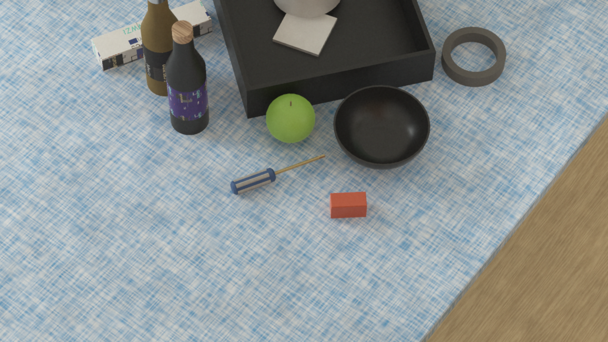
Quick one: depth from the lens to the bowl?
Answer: The bowl sits about 2.52 metres away.
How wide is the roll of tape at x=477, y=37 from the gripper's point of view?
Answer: It measures about 0.1 metres.
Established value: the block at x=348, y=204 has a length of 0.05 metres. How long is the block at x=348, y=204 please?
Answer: It's 0.05 metres.
